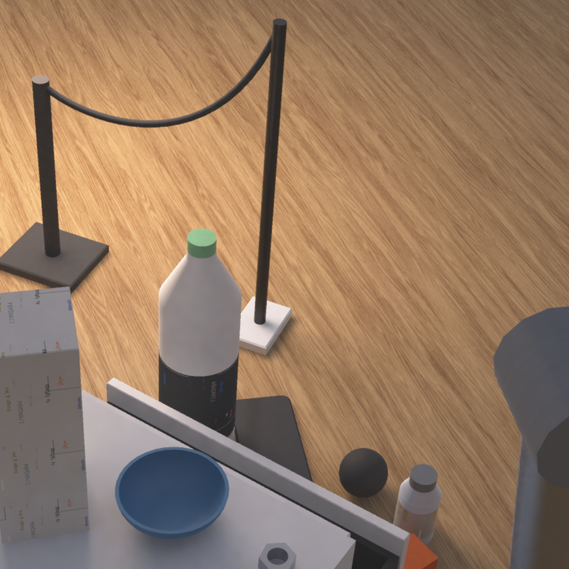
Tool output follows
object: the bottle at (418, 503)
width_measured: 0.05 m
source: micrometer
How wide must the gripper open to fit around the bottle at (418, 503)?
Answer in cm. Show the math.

True size = 5.0 cm (your figure)
So the width is 5.0 cm.
